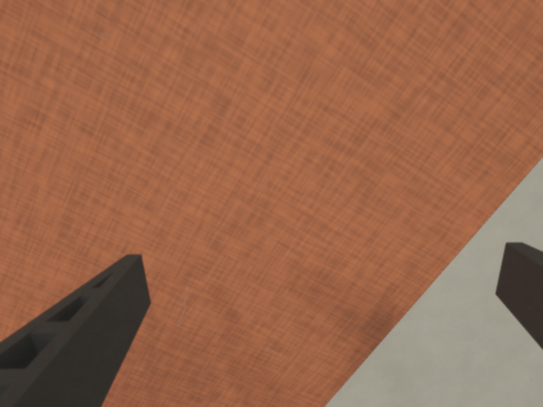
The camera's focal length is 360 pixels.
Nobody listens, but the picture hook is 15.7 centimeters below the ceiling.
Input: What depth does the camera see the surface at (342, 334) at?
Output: 17.3 centimeters
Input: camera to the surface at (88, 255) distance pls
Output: 15 centimeters
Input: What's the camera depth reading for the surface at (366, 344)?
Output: 17.6 centimeters
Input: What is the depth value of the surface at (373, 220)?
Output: 15.1 centimeters
